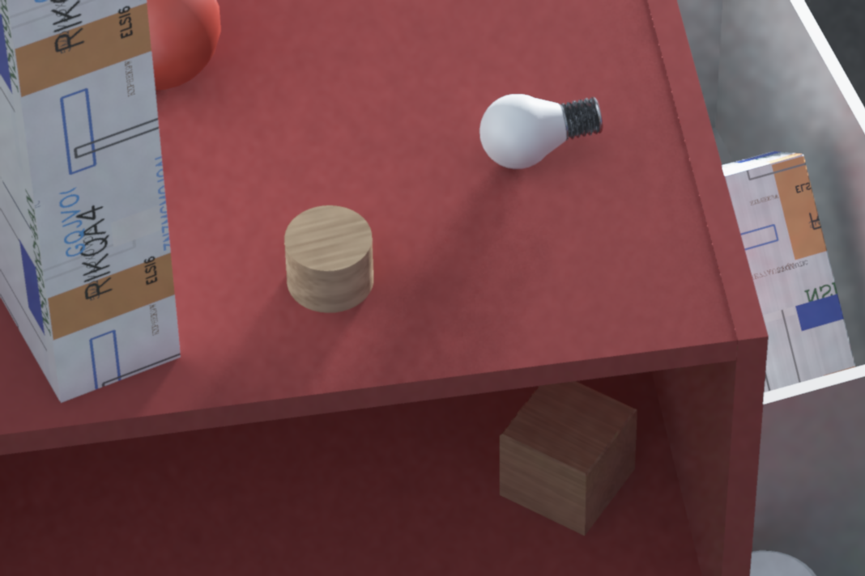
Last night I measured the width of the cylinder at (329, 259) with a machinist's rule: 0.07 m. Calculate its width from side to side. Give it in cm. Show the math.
Physical size = 7.0 cm, as given
So the width is 7.0 cm.
